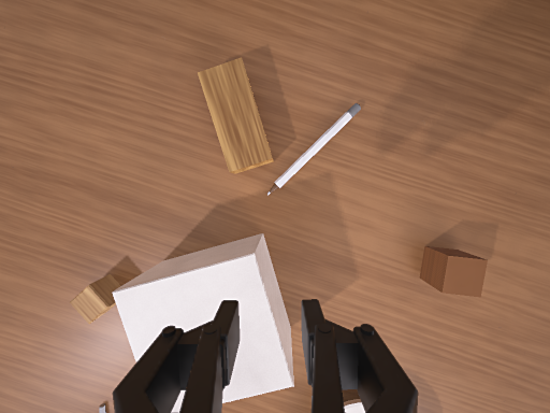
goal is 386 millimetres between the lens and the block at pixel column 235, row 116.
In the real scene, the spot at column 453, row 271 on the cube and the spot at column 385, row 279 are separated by 55 millimetres, point to point.
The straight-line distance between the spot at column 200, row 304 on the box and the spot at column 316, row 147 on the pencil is 157 millimetres.
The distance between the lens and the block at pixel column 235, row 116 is 191 millimetres.
